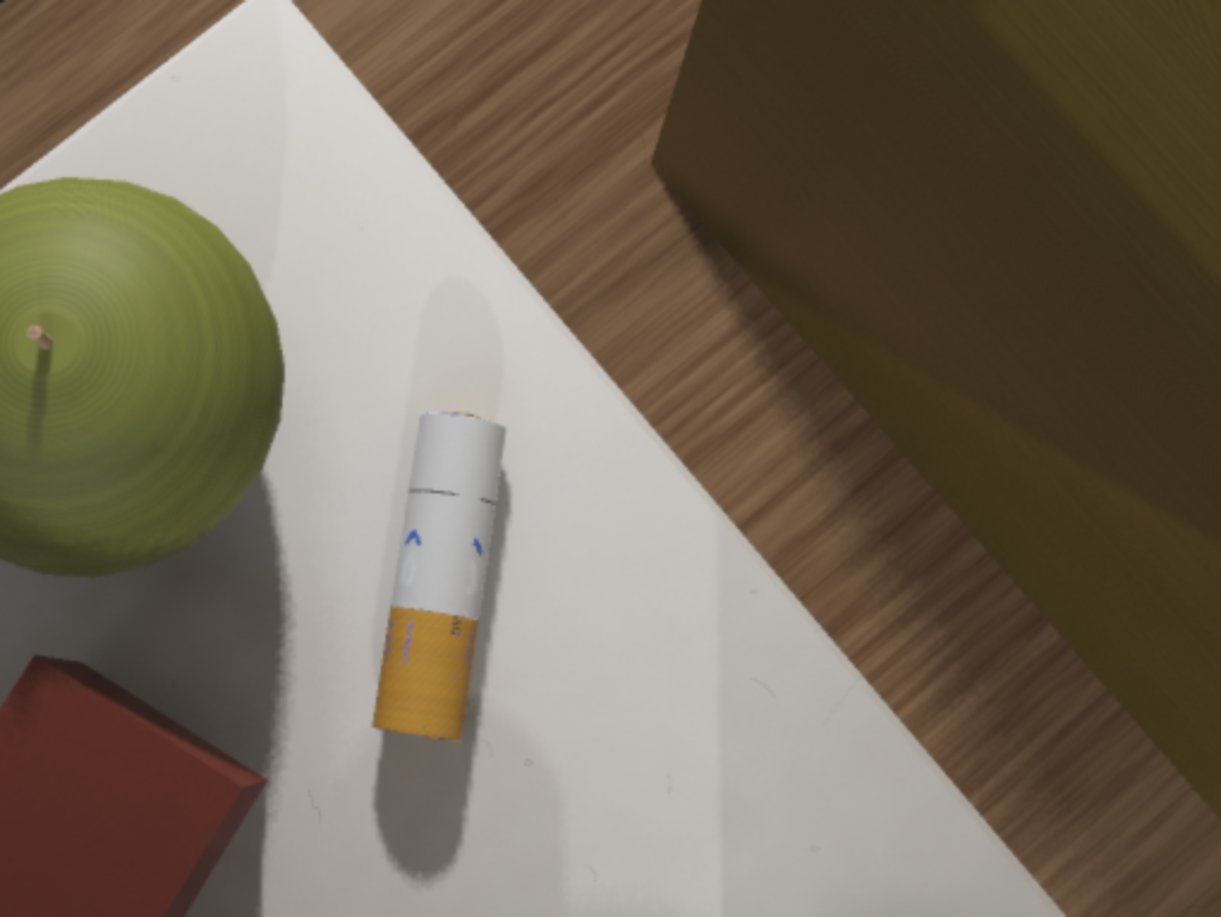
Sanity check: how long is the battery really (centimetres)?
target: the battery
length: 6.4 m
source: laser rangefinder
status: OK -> I think there's been a mix-up: it looks like 6.4 cm, not 6.4 m.
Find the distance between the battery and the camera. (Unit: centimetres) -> 41 cm
